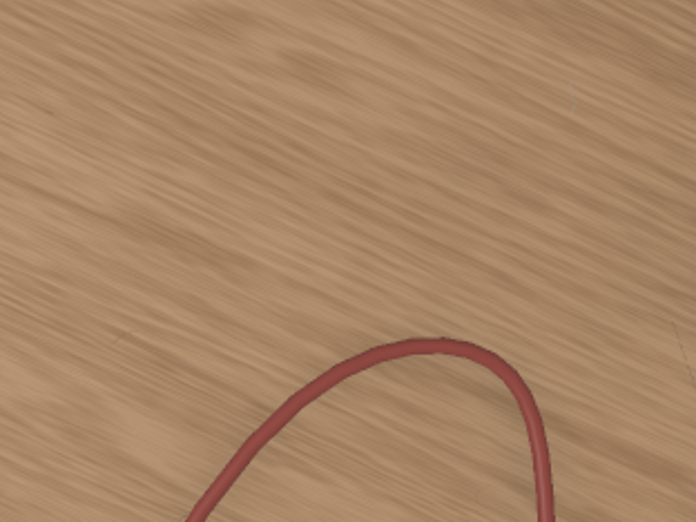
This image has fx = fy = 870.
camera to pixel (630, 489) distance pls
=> Roughly 258 mm.
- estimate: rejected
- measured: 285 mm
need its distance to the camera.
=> It's 285 mm.
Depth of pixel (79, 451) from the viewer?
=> That's 252 mm.
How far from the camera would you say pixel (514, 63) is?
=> The camera is 278 mm from pixel (514, 63).
